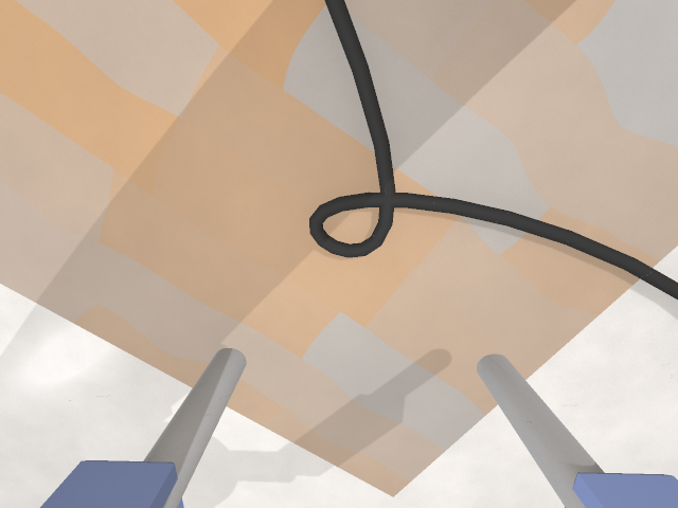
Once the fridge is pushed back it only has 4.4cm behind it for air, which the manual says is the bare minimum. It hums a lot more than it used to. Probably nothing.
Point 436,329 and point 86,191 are 17.8cm apart.
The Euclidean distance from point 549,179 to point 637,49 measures 5.2cm.
